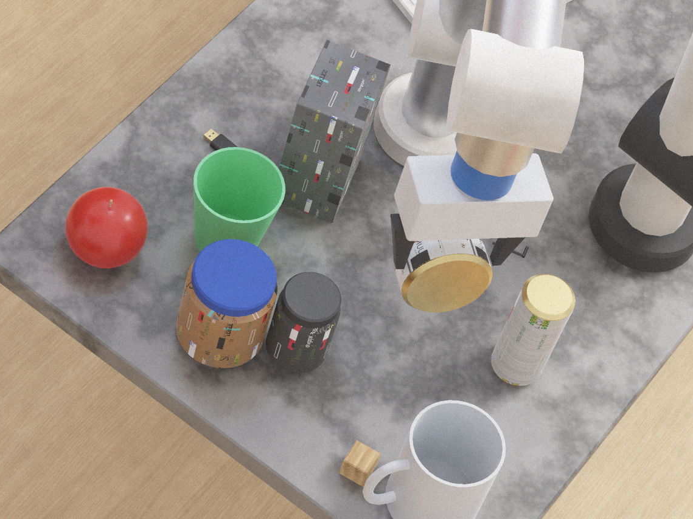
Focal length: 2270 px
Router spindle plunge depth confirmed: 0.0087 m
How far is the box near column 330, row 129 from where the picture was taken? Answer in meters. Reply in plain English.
The box near column 330, row 129 is at a depth of 2.22 m.
